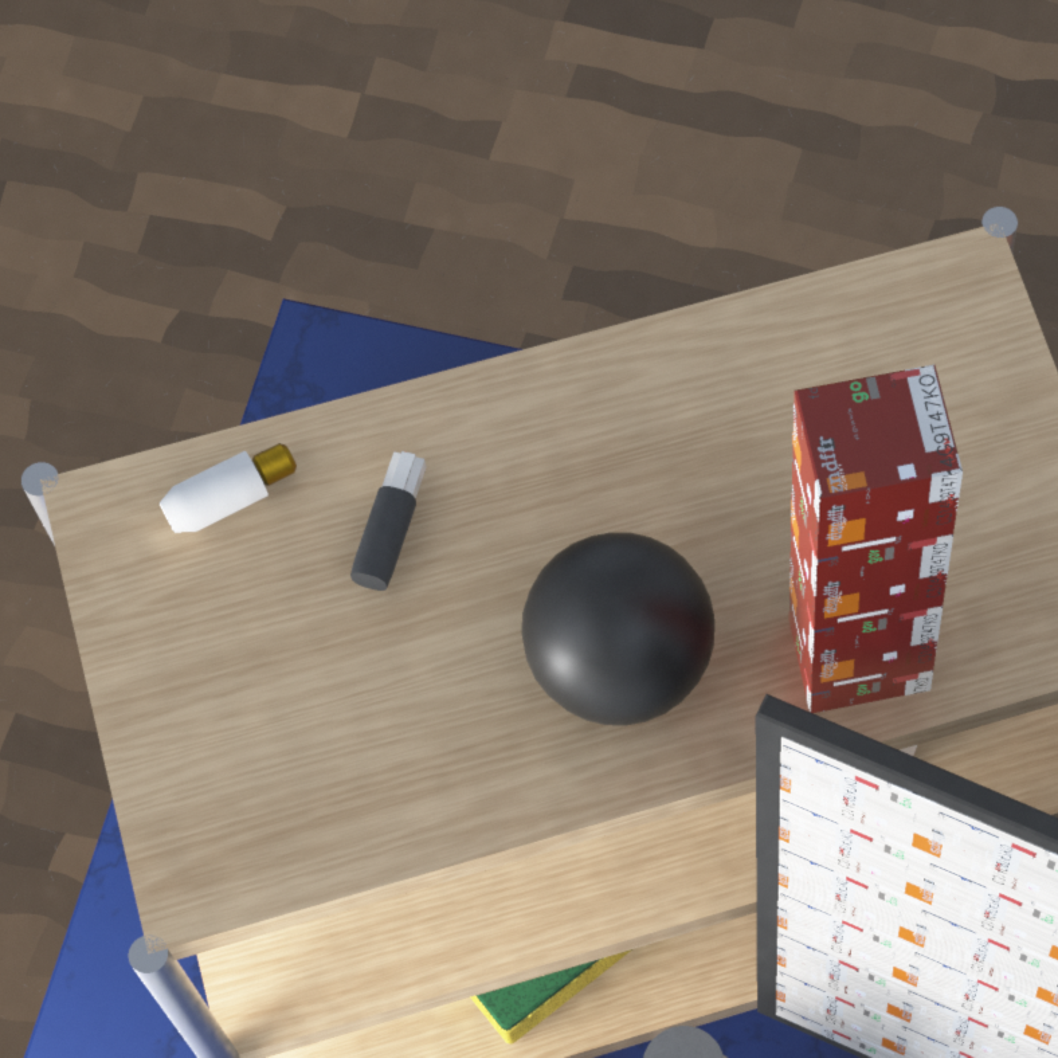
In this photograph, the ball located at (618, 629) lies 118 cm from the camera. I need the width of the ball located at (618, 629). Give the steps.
Distance ≈ 118.0 cm (from the question)
Endpoints: (521, 628), (713, 628)
Size in the image = 713 - 521 = 192 px
Focal length ≈ 2960 px
Physical size = distance · size in the image / focal length = 118.0 · 192 / 2960 = 7.7 cm
